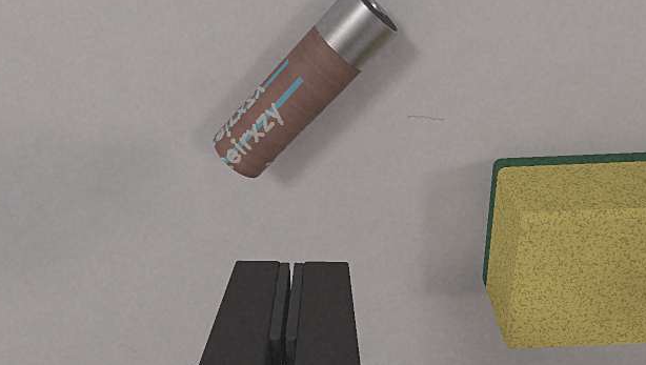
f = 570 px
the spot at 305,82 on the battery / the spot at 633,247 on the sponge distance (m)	0.119
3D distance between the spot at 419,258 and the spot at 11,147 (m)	0.163
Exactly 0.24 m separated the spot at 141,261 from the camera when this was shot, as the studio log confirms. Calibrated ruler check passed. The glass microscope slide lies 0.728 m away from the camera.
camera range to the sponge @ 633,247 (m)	0.182
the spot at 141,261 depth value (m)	0.24
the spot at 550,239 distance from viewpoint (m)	0.181
